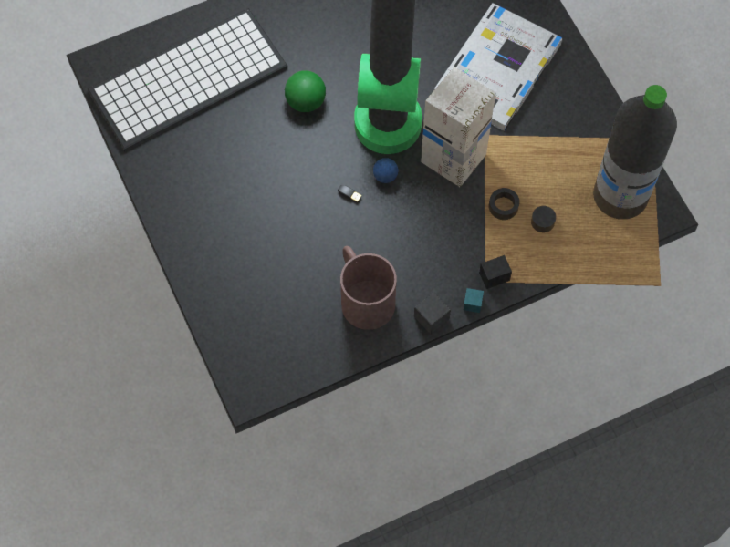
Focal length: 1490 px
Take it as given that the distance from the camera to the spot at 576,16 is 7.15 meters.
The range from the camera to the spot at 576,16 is 7.15 meters.
